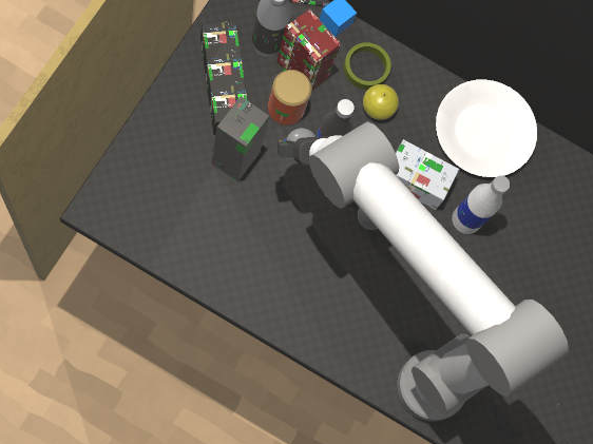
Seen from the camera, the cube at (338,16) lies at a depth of 2.23 meters.
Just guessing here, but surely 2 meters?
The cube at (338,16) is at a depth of 2.23 meters.
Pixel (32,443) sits 2.72 meters from the camera.
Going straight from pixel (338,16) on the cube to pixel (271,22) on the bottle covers 0.19 meters.
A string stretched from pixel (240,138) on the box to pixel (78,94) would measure 0.41 meters.
